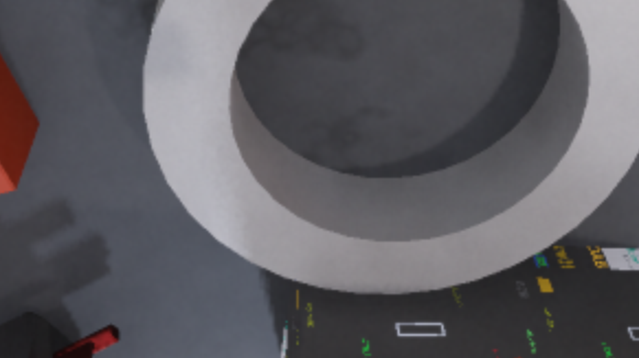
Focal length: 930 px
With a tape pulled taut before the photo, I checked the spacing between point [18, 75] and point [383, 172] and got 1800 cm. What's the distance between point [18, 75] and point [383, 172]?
That 1800 cm doesn't fit this picture. I'd estimate 8.7 cm.

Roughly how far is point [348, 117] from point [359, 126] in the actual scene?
0.4 cm

